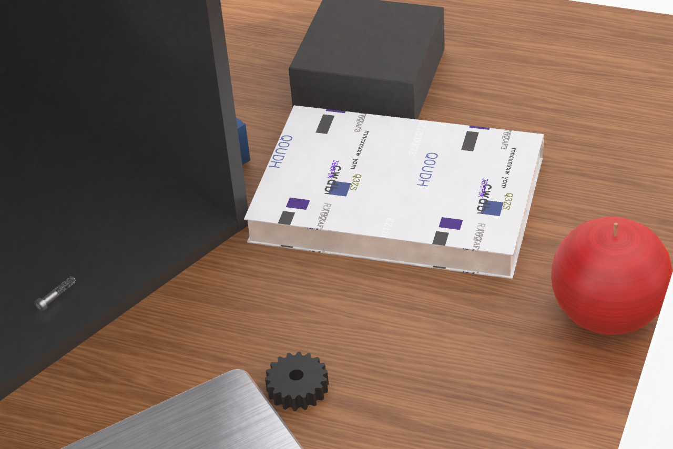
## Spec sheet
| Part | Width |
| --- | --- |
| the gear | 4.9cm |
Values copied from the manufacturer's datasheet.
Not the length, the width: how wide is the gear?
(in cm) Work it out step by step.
True size ≈ 4.9 cm, as given
There's nothing to calculate: the width is 4.9 cm.
